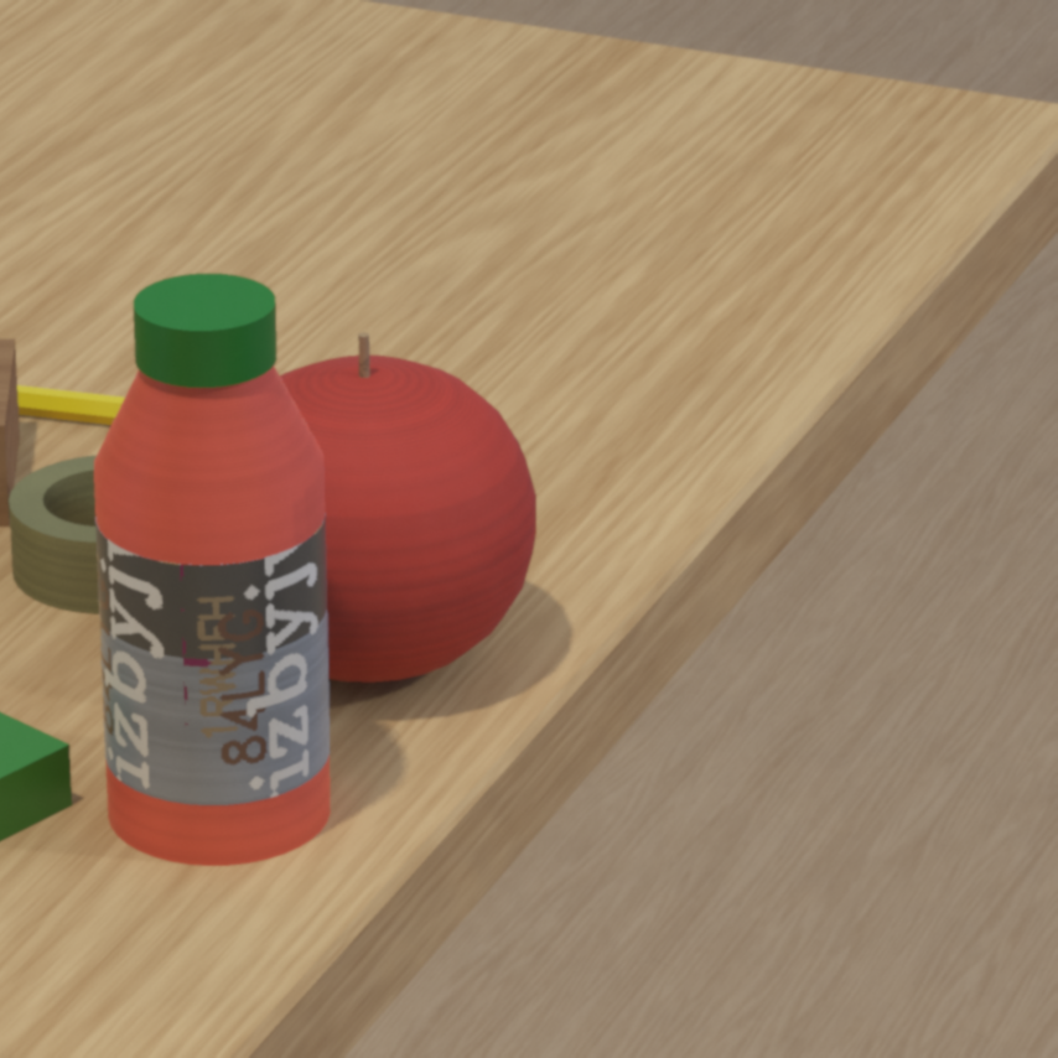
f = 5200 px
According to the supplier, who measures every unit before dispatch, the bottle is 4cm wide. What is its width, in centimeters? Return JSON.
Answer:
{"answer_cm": 4}
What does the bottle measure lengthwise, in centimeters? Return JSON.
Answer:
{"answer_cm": 10.6}
